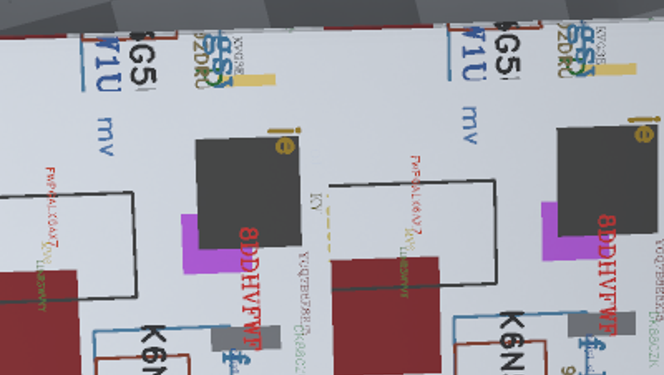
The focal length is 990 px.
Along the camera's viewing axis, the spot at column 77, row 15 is 226 mm out.
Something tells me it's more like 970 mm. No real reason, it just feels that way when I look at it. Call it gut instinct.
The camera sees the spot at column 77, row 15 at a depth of 226 mm.
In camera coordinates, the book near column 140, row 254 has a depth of 202 mm.
